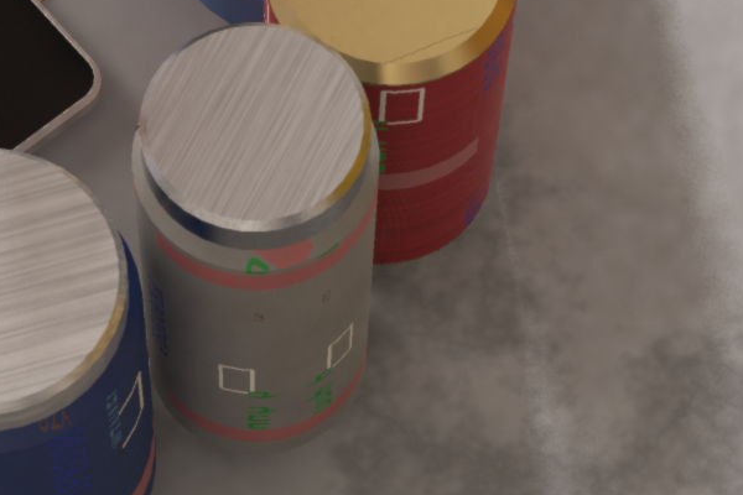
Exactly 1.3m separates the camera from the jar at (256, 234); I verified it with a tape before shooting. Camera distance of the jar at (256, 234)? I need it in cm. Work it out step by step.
Depth = 130.0 cm (as stated)
There's nothing to calculate: the depth is 130.0 cm.
